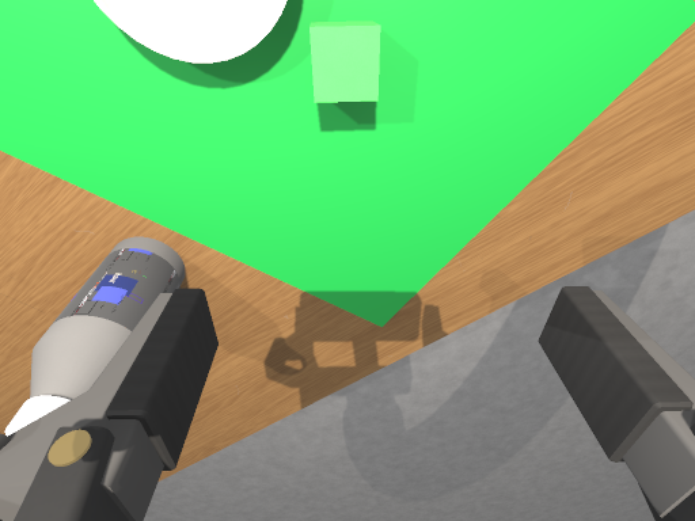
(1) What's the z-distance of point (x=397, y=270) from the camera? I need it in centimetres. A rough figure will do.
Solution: 30 cm
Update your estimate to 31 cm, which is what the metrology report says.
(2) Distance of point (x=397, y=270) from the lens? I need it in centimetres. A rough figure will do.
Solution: 31 cm
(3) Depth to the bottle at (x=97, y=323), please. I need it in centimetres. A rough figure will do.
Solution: 21 cm
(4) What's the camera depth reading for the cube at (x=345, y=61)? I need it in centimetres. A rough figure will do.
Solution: 18 cm
